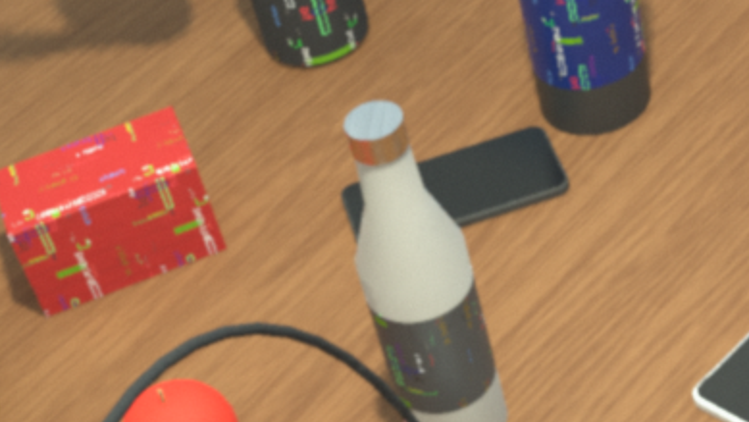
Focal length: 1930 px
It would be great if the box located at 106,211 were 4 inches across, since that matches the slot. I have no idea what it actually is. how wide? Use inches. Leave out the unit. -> 4.9
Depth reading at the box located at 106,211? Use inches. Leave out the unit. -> 47.9
